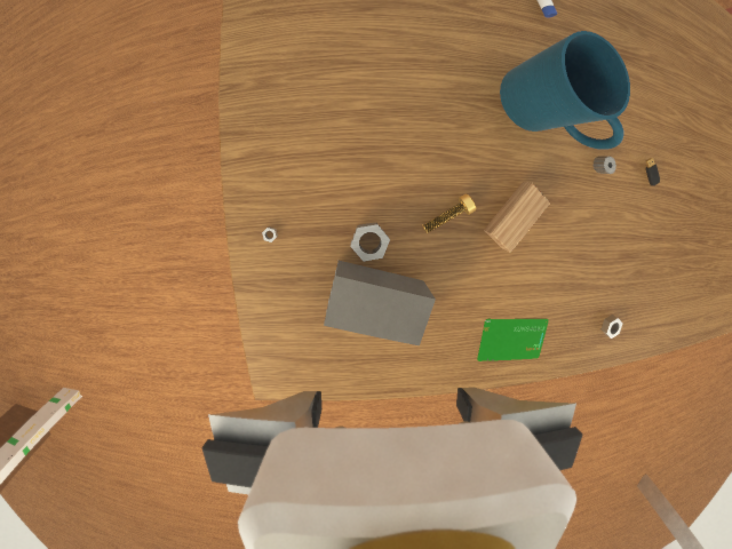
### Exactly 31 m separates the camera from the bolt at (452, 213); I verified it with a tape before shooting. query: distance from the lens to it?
31 m can't be right. It looks like about 31 cm.

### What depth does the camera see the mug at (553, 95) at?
Roughly 20.8 cm

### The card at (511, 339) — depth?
Roughly 36.5 cm

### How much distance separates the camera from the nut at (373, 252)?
Roughly 32 cm

